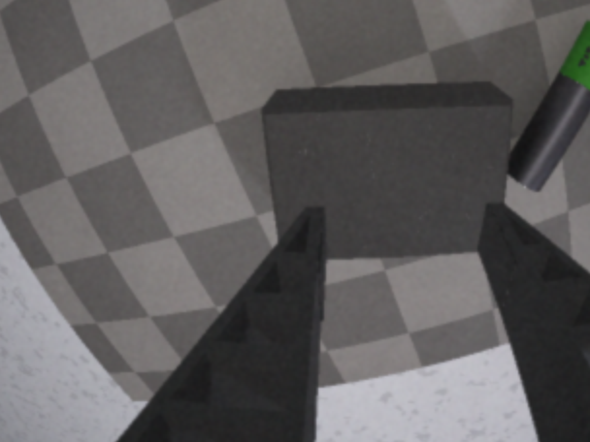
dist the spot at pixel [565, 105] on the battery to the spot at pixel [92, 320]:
262 mm
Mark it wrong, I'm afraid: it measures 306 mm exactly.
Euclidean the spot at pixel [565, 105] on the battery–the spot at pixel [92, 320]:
306 mm
